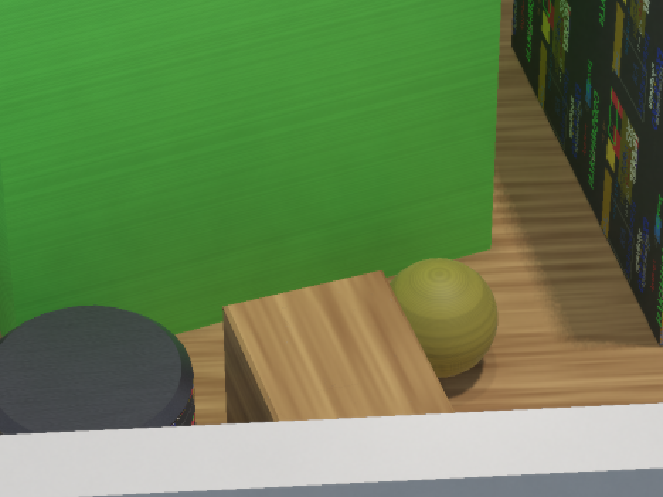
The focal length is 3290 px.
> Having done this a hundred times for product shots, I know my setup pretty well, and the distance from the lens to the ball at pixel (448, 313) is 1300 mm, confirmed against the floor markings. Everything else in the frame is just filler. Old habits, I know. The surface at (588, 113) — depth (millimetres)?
1385 mm.
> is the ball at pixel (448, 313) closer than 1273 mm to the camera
No.
